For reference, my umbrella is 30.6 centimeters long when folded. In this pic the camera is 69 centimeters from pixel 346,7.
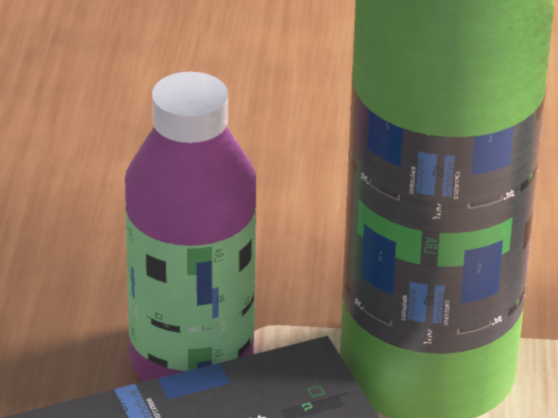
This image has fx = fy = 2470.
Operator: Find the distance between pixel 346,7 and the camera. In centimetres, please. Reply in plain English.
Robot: That's 69 centimeters.
